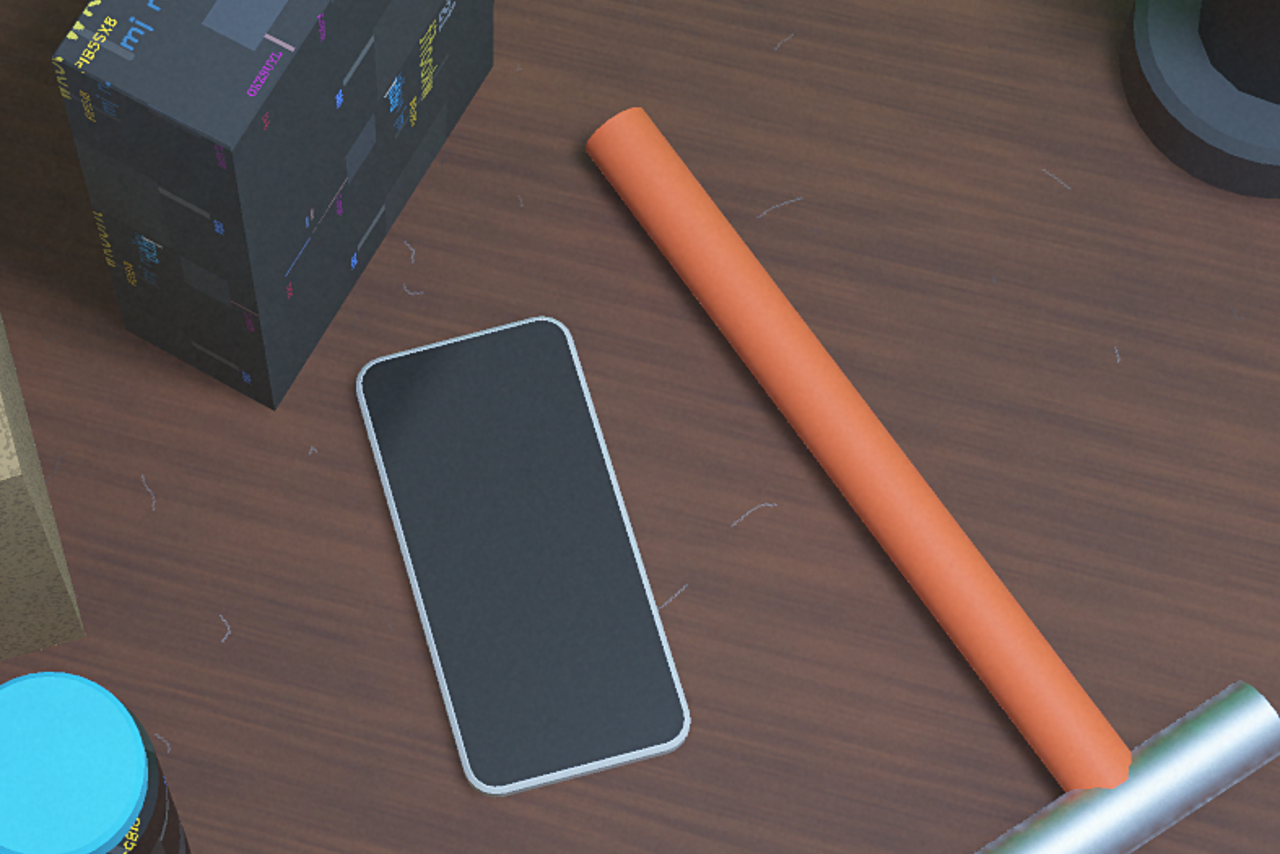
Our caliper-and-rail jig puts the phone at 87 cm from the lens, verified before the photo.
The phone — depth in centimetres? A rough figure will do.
87 cm
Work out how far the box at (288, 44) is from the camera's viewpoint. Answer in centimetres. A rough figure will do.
approx. 75 cm
